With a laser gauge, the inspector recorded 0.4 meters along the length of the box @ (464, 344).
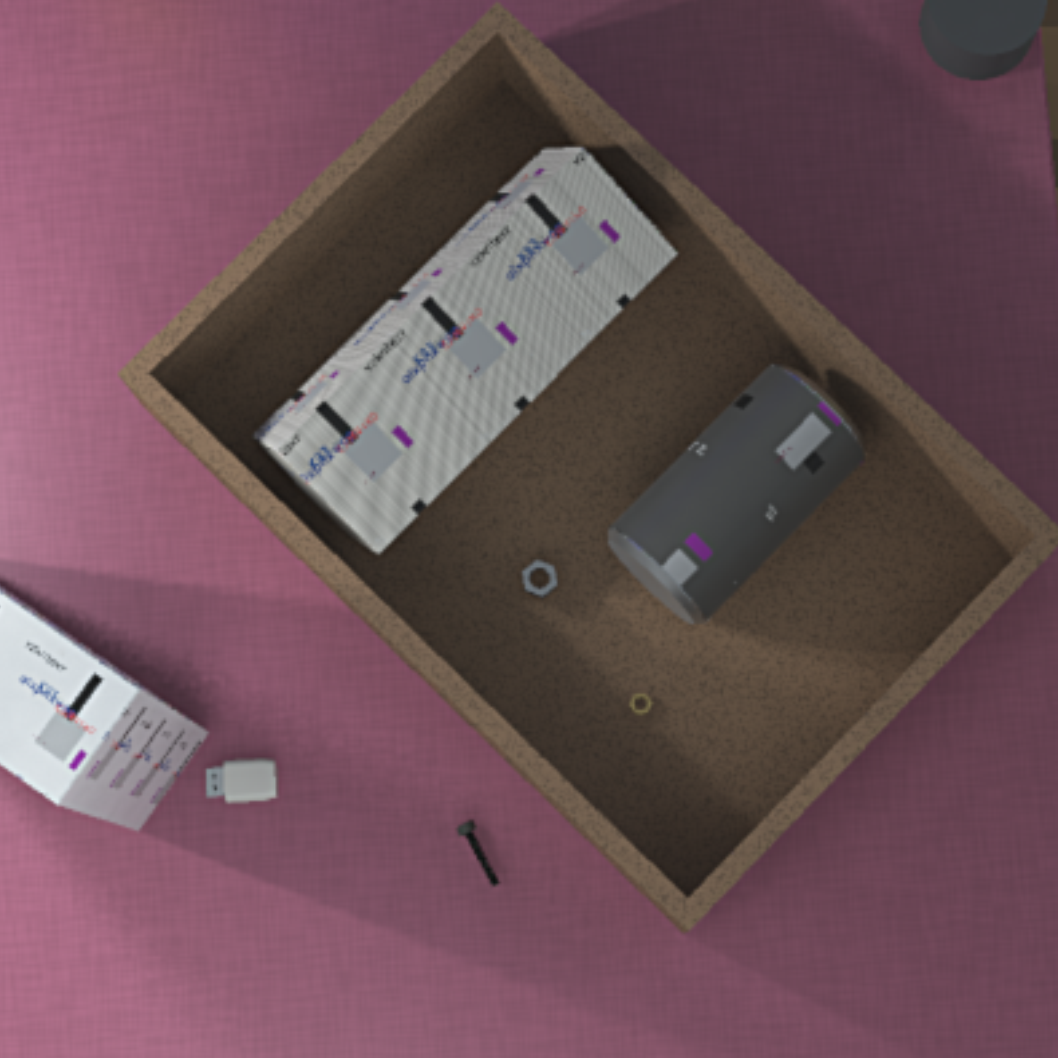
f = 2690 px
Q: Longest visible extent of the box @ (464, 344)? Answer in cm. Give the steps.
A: Physical size = 40.0 cm (as stated)
No estimate is needed, so the answer is 40.0 cm.
